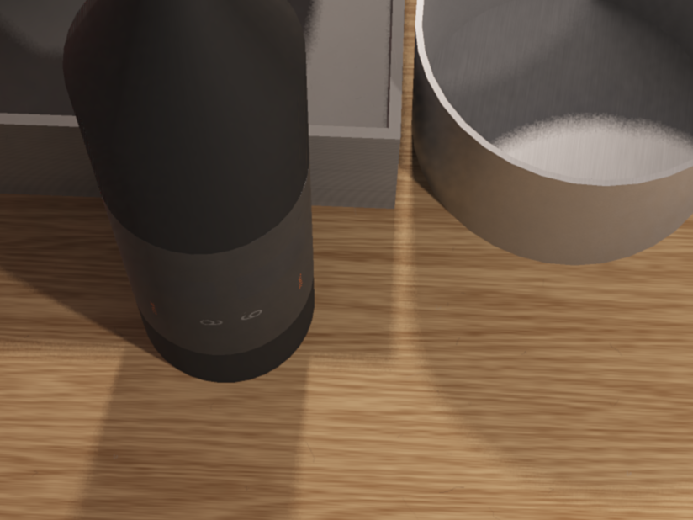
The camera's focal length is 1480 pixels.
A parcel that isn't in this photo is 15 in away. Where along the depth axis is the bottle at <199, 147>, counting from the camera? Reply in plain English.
Maybe 20.4 in.
